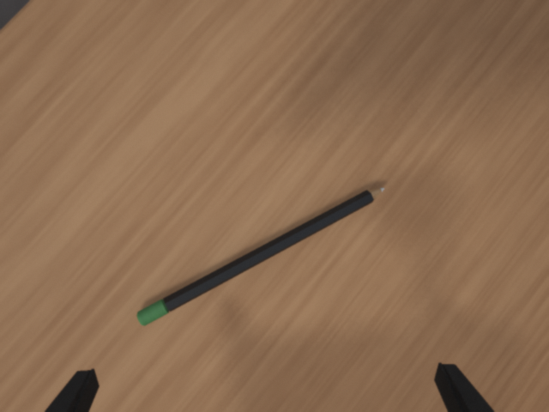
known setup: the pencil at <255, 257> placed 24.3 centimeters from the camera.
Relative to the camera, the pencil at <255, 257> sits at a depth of 24.3 centimeters.
